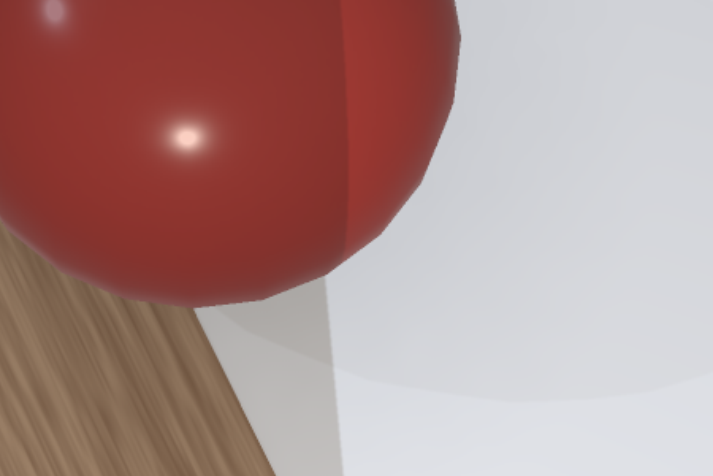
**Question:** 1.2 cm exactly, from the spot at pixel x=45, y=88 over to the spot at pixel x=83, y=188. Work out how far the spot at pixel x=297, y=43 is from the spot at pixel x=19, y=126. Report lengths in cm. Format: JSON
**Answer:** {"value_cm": 3.3}

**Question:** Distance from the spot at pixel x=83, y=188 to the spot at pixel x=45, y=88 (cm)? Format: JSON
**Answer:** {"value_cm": 1.2}

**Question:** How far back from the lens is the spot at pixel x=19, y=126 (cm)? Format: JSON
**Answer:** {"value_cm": 19.4}

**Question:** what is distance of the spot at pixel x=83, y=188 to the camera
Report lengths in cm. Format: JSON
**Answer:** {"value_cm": 19.4}

